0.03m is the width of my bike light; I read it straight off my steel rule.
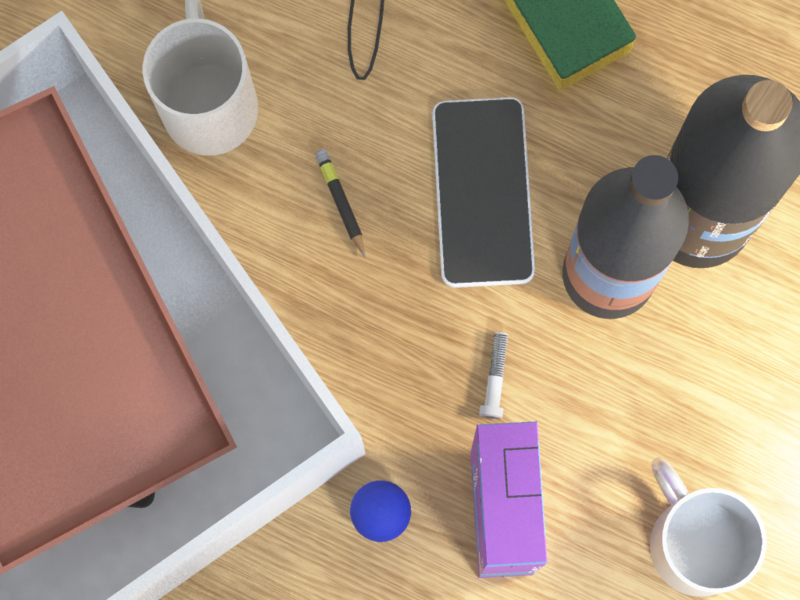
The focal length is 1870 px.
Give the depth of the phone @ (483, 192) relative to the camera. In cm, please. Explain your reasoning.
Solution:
Real span ≈ 7.5 cm
Edges: (436, 195), (528, 189)
Span in pixels = sqrt((528 - 436)^2 + (195 - 189)^2) = 92 px
Depth = focal length * real span / span in pixels = 1870 * 7.5 / 92 = 152.4 cm
